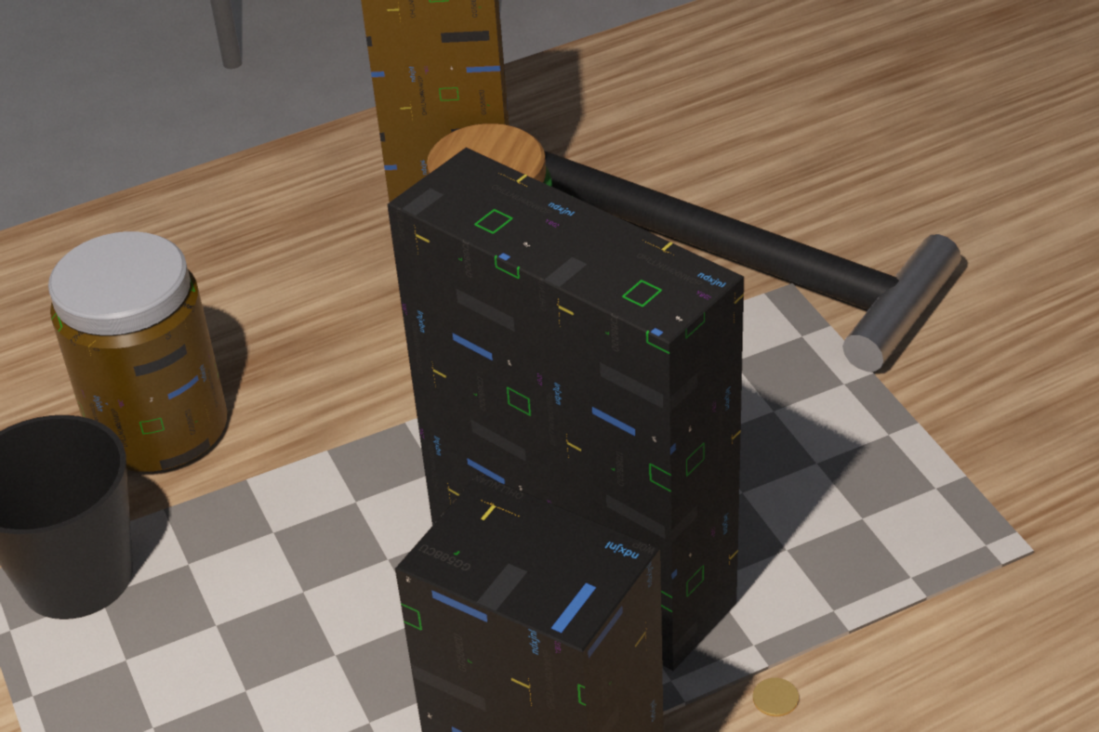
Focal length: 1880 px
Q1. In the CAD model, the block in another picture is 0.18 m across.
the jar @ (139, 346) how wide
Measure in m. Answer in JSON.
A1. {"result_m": 0.077}

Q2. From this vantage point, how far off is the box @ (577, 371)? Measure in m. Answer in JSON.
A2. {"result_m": 0.859}

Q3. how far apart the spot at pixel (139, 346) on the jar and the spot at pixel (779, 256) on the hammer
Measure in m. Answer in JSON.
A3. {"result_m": 0.394}

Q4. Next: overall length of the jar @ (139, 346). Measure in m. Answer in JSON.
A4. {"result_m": 0.136}

